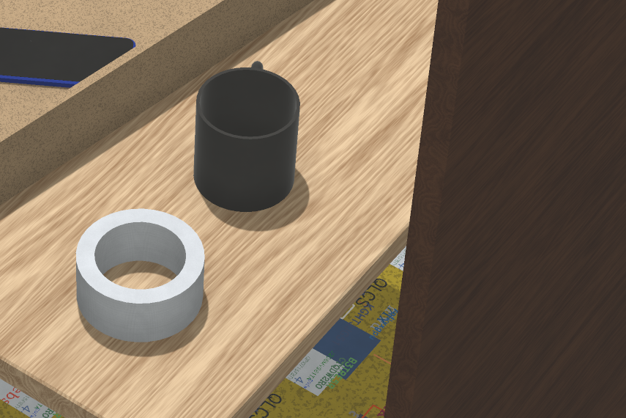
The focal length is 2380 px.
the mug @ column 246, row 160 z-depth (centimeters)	203
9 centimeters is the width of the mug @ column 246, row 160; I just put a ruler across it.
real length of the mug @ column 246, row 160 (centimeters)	13
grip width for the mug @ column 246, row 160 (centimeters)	9
